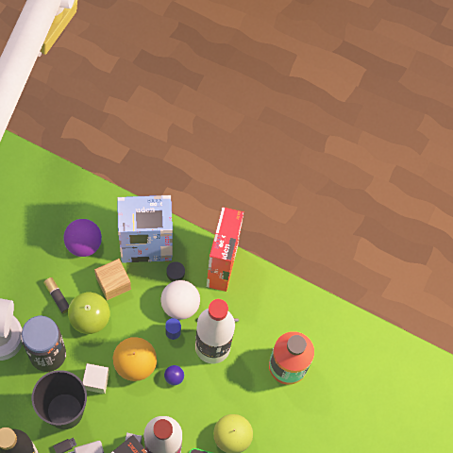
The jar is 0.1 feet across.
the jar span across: 0.1 feet.
